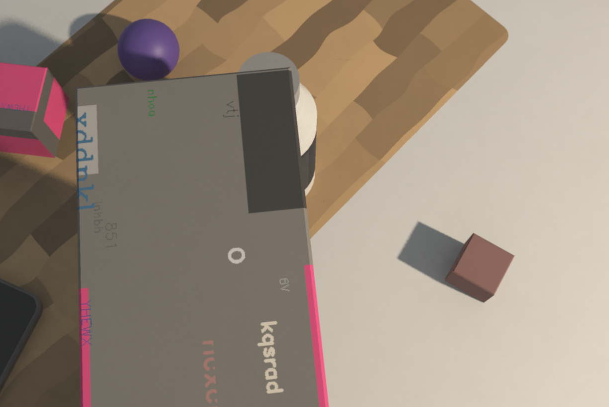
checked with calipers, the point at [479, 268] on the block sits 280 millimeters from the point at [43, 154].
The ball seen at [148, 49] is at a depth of 462 millimeters.
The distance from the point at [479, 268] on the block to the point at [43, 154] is 280 millimeters.
